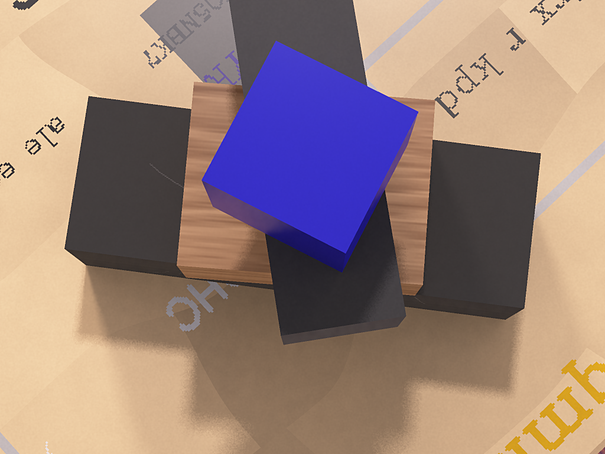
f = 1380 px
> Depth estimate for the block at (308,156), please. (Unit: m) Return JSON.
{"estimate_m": 0.29}
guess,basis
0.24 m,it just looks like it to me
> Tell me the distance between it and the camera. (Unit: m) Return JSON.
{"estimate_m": 0.29}
